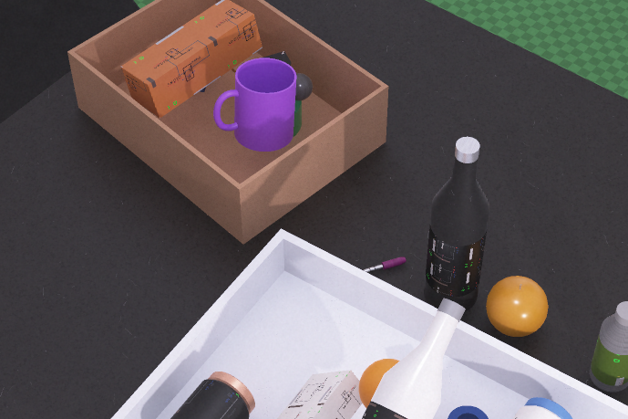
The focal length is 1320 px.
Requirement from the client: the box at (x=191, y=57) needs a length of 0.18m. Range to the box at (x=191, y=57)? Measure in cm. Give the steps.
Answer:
Real span ≈ 22.4 cm
Endpoints: (132, 97), (254, 16)
Span in the image = √((254 - 132)² + (97 - 16)²) = 146 px
Depth = focal length × real span / span in the image = 1320 × 22.4 / 146 = 202.5 cm
